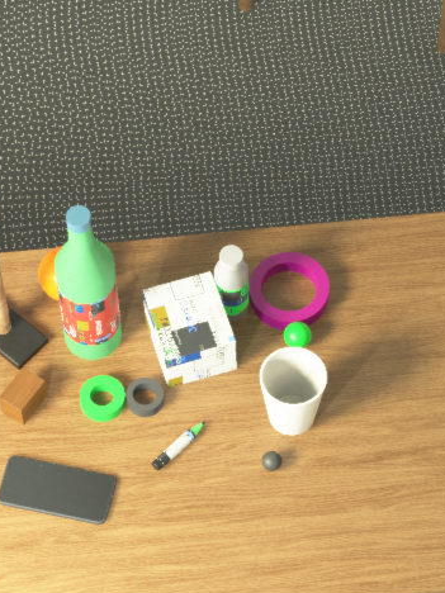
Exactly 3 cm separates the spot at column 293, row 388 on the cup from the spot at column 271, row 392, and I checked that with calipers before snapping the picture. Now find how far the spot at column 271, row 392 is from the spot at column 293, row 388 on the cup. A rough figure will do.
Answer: 3 cm.
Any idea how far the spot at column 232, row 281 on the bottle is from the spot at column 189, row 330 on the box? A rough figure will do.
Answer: 7 cm.
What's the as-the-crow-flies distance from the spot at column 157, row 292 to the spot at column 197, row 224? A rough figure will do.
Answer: 93 cm.
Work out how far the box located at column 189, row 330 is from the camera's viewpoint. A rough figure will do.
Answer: 257 cm.
